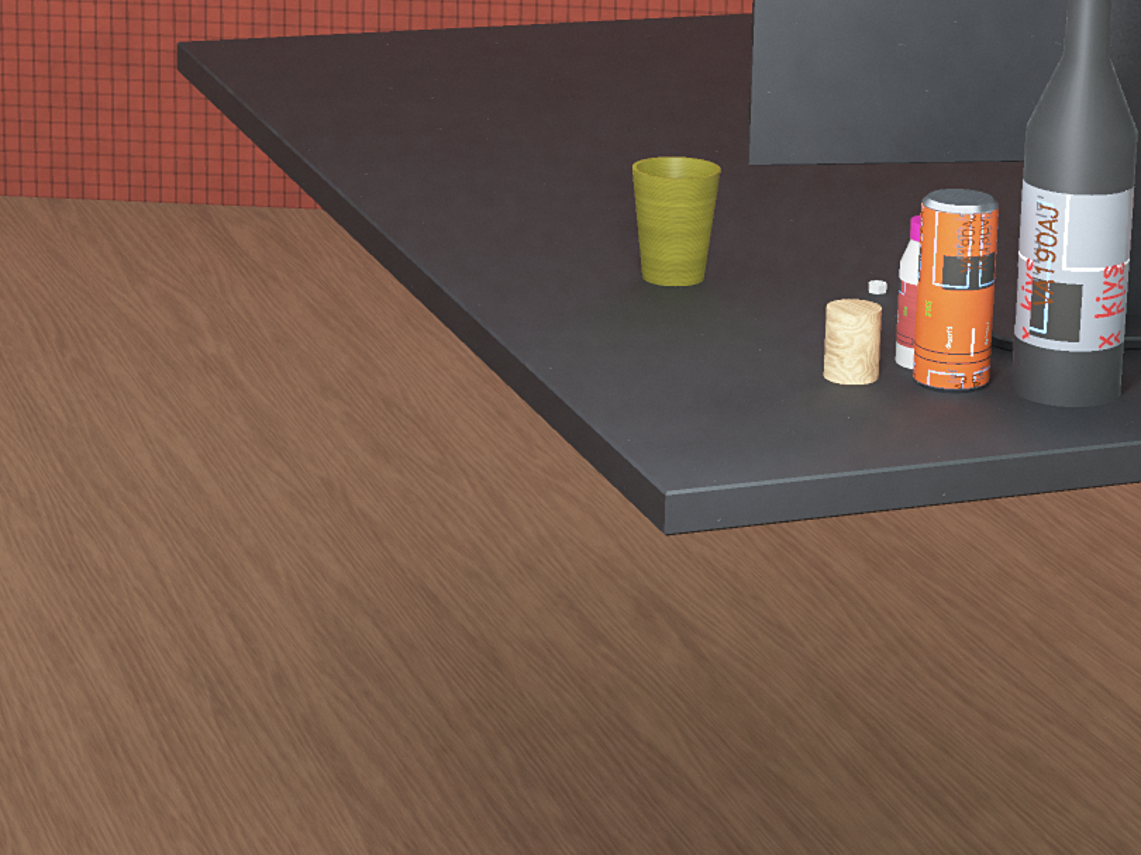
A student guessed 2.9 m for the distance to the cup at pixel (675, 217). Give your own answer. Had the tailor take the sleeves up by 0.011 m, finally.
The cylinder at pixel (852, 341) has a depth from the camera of 2.4 m.
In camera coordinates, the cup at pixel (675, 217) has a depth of 2.6 m.
